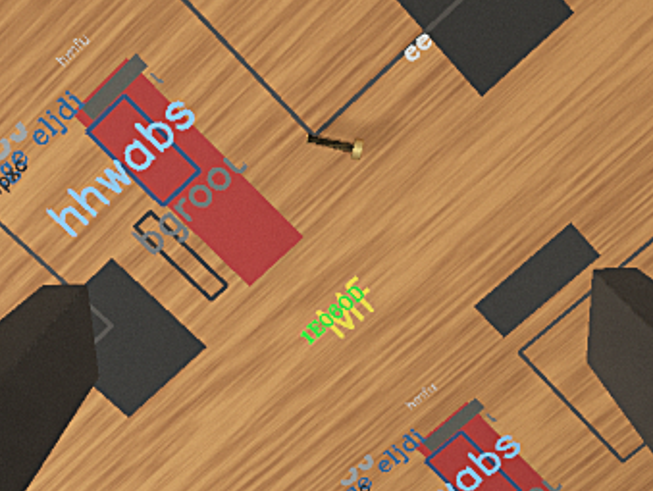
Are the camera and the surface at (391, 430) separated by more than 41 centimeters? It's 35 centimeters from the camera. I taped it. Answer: No
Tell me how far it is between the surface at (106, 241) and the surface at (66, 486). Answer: The 3D distance between the surface at (106, 241) and the surface at (66, 486) comes to 12.7 centimeters.
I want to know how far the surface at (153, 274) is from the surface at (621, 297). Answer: The surface at (153, 274) and the surface at (621, 297) are 22.3 centimeters apart.
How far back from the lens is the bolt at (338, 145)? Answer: Along the camera's viewing axis, the bolt at (338, 145) is 30.3 centimeters out.
